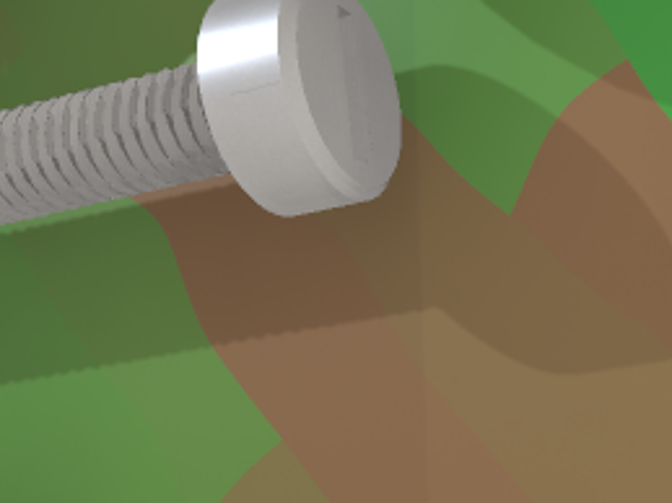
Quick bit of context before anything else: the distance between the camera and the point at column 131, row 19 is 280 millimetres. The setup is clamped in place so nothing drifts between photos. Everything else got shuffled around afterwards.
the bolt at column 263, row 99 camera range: 208 millimetres.
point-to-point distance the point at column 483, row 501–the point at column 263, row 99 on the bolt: 85 millimetres.
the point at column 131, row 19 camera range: 280 millimetres.
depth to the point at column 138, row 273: 270 millimetres.
